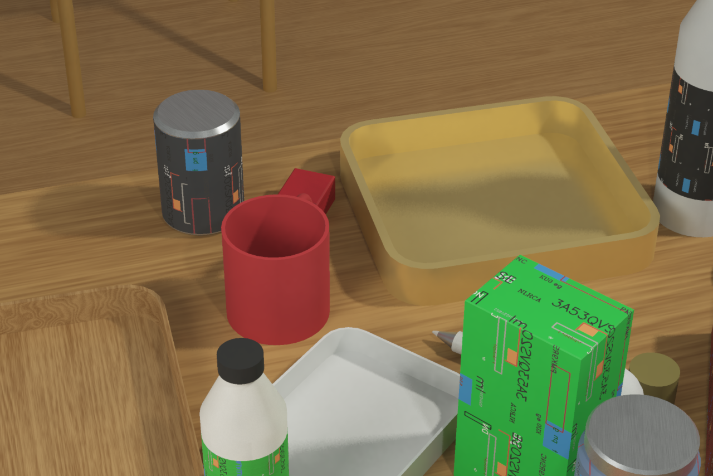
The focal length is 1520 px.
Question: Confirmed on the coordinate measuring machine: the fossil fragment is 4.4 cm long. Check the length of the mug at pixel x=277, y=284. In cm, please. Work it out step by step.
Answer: Distance ≈ 123.2 cm
Opposite edges: (273, 194), (279, 344)
Size in pixels = sqrt((279 - 273)^2 + (344 - 194)^2) = 150 px
Physical size = distance * size in pixels / focal length = 123.2 * 150 / 1520 = 12.2 cm
